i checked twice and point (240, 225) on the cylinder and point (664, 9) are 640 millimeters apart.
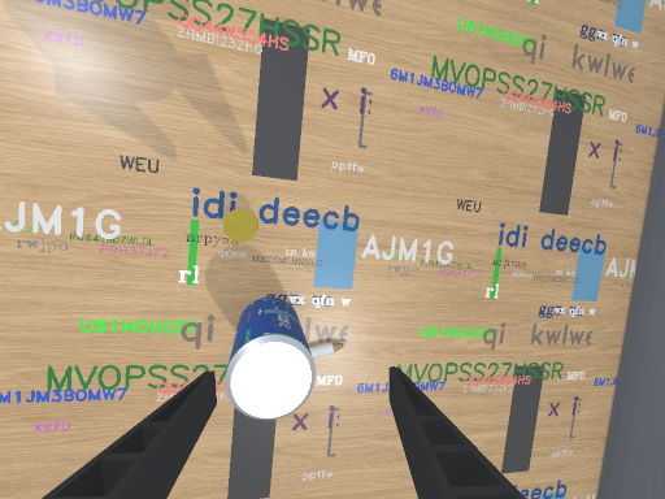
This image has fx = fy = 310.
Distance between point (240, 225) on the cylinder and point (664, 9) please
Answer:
640 millimeters
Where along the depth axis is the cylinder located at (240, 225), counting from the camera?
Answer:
approx. 294 millimeters
